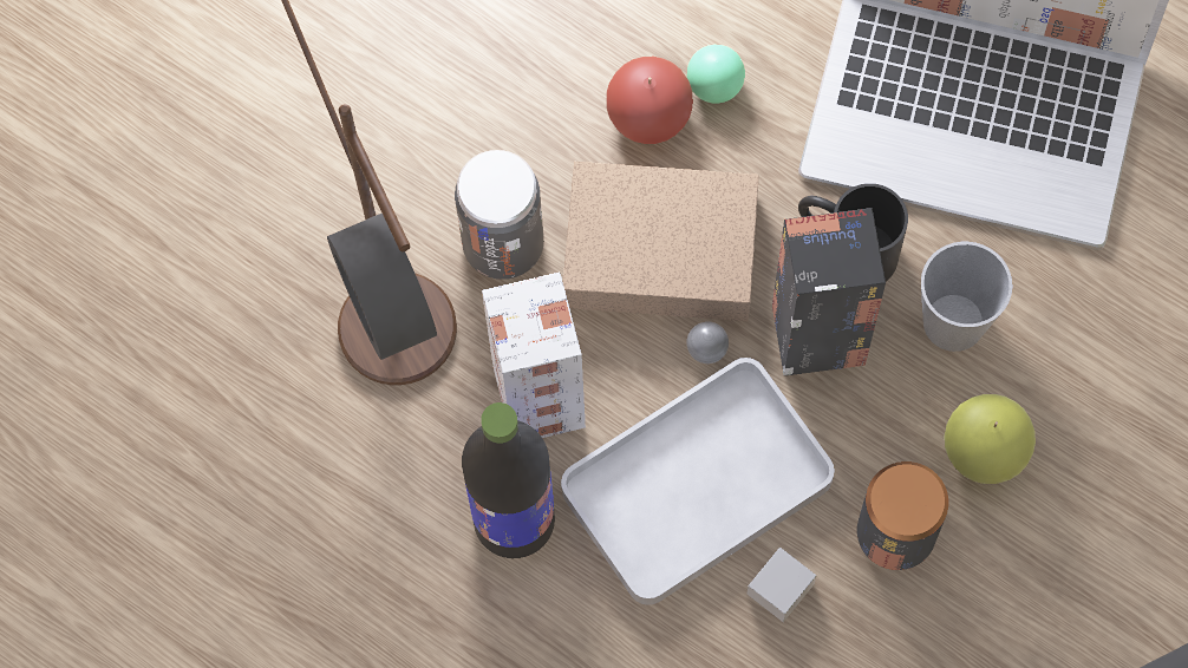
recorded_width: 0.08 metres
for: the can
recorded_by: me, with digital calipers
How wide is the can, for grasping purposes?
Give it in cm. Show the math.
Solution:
Actual span: about 8.0 cm (from the question)
There's nothing to calculate: the width is 8.0 cm.
